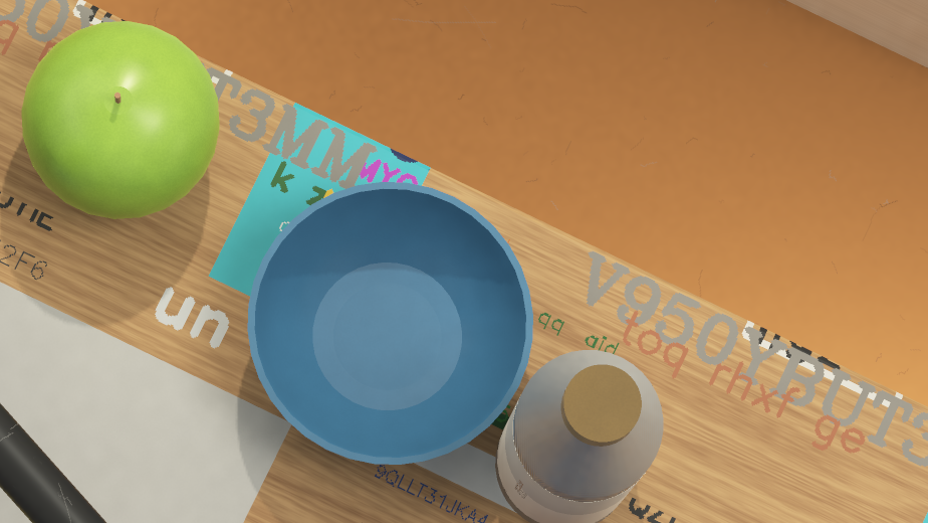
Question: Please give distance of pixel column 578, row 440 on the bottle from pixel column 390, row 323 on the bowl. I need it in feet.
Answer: Looks like 0.6 ft.

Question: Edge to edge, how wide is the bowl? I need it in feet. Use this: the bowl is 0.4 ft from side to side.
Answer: 0.4 ft

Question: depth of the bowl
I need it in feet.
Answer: 5.7 ft.

